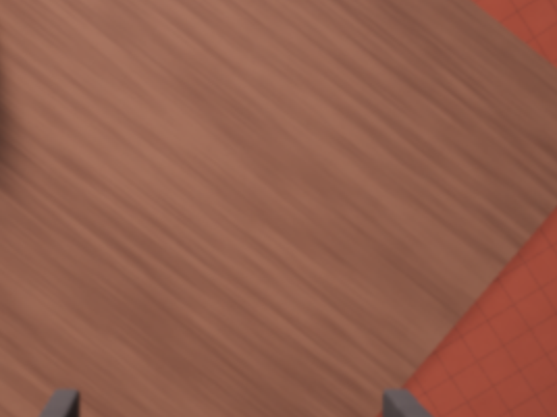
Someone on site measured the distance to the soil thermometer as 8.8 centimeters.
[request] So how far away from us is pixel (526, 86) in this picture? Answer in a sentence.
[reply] The depth is 28 centimeters.
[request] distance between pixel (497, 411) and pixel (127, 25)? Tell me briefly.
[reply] Approximately 25.8 centimeters.
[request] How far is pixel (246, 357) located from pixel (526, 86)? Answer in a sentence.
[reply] My estimate is 18.3 centimeters.
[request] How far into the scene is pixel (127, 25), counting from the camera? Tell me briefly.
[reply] 25.8 centimeters.
